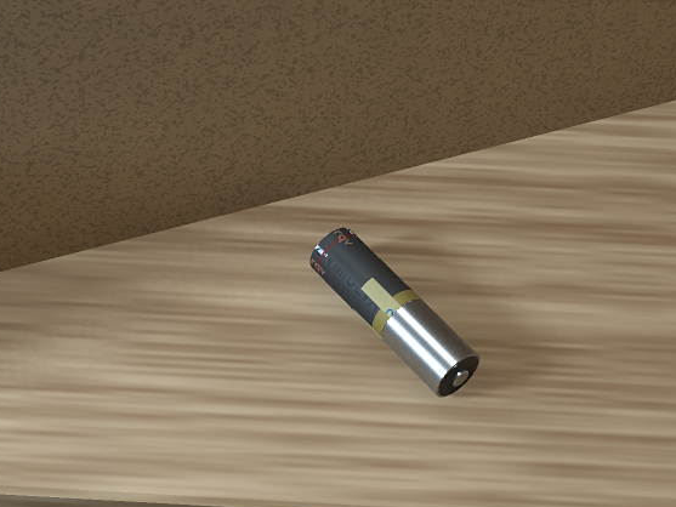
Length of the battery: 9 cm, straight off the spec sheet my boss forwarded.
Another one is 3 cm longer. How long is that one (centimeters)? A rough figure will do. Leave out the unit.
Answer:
12
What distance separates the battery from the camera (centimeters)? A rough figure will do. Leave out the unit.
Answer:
53
